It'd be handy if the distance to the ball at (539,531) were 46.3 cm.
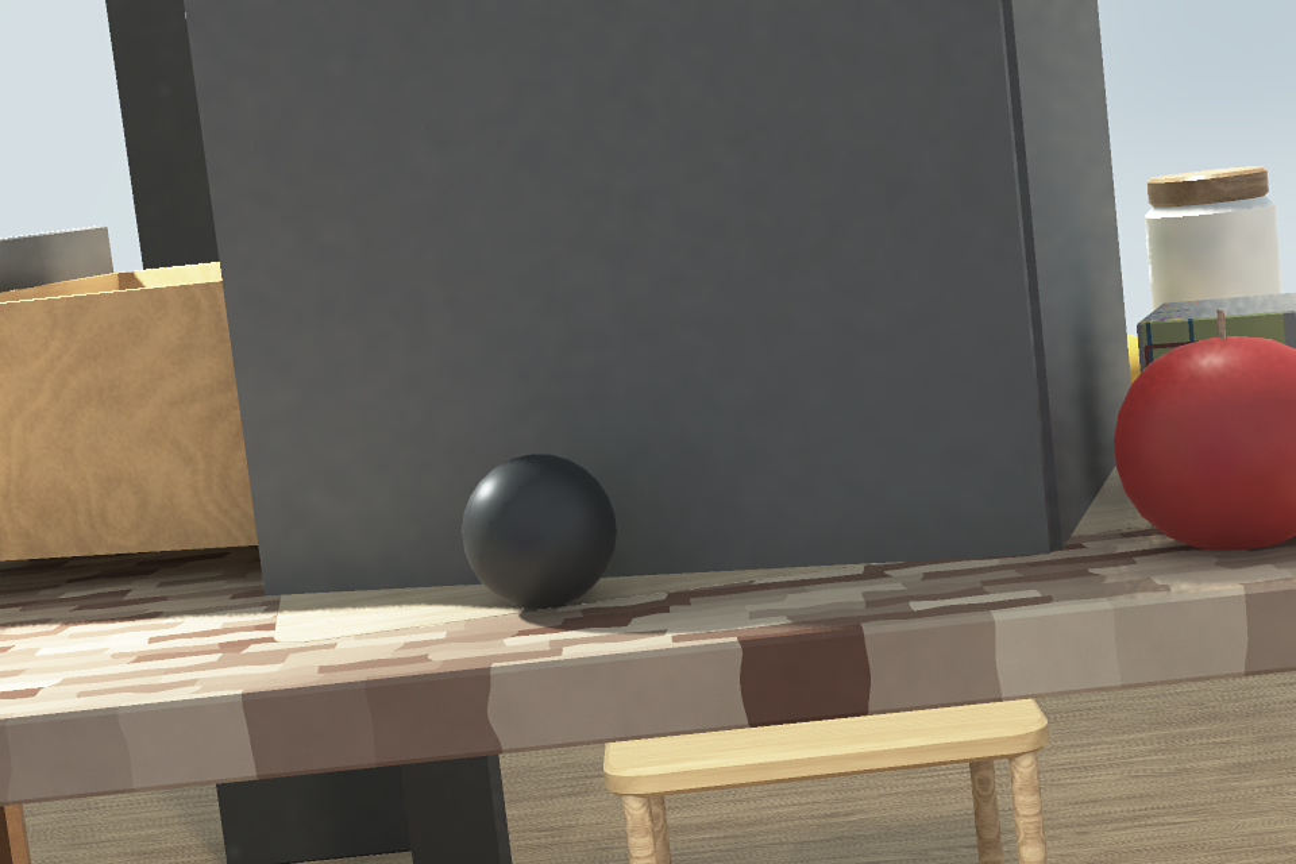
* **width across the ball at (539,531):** 5.6 cm
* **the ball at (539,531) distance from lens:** 81.9 cm
